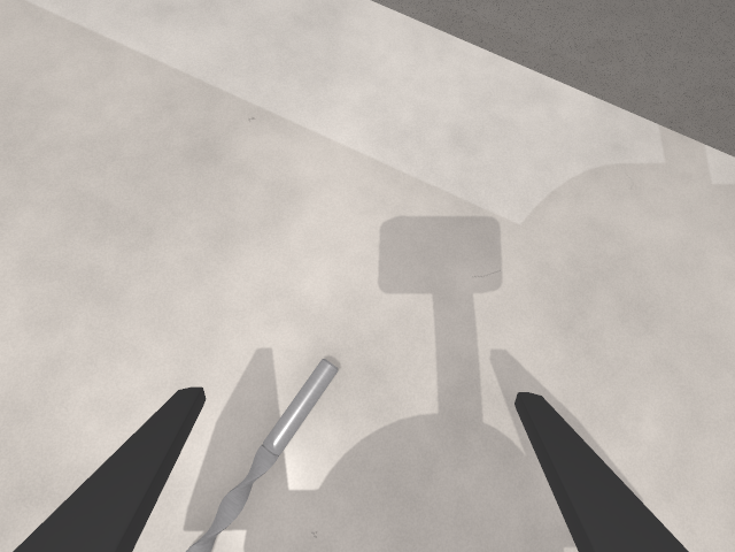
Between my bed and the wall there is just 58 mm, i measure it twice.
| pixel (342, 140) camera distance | 175 mm |
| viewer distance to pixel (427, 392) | 148 mm |
